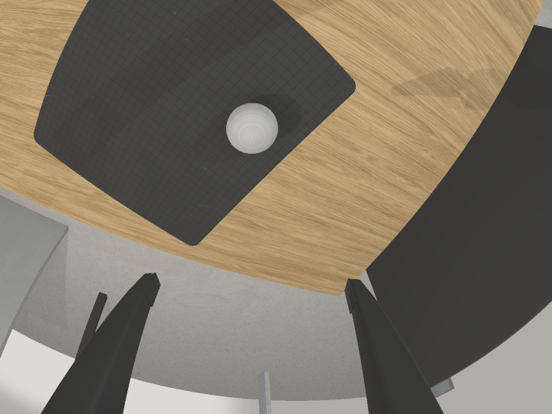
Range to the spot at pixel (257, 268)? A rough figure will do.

~0.54 m

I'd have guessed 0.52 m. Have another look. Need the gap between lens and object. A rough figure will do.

~0.54 m

